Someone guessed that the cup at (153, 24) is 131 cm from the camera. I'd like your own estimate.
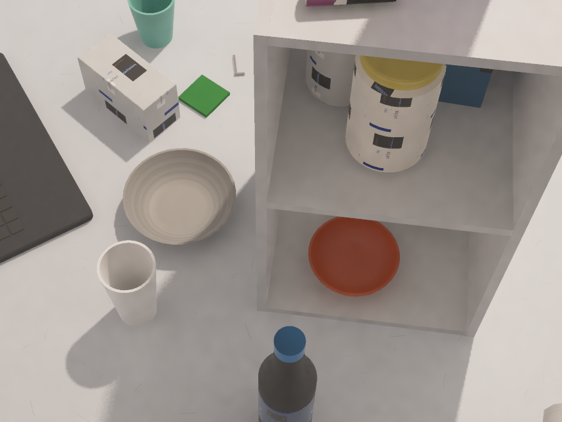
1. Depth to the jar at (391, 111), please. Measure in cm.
85.9 cm
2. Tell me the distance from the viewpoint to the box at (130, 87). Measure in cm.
123 cm
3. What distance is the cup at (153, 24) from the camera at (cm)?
130.4 cm
